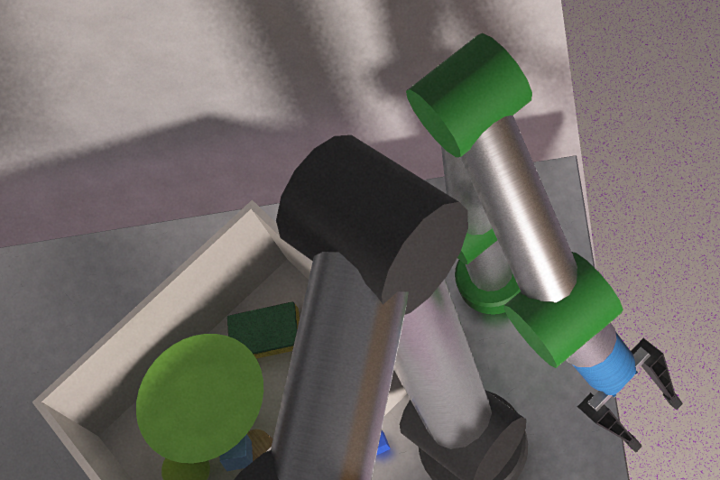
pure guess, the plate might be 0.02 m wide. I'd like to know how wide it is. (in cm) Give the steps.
Distance ≈ 145.4 cm
Edge pixels: (151, 447), (248, 350)
Size in pixels = √((248 - 151)² + (447 - 350)²) = 137 px
Focal length ≈ 1070 px
True size = distance · size in pixels / focal length = 145.4 · 137 / 1070 = 18.6 cm
